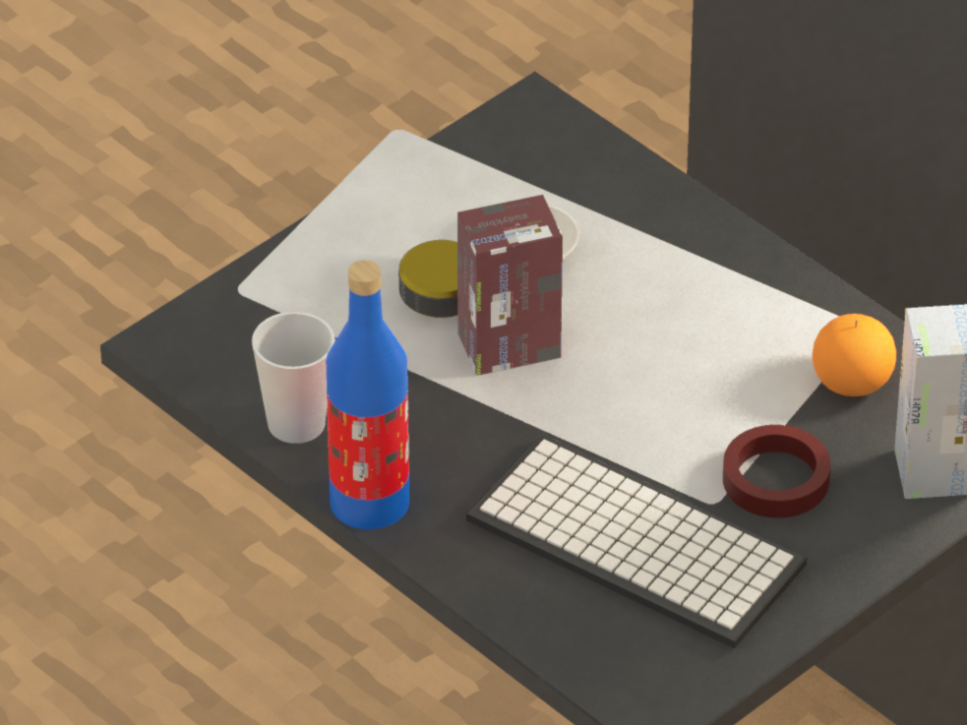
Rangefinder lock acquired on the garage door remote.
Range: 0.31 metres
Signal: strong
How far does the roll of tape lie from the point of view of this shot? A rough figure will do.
Its depth is about 4.9 metres.
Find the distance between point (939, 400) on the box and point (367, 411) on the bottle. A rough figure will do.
I get 0.5 metres.
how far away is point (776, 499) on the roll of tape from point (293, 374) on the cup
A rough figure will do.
0.5 metres or so.
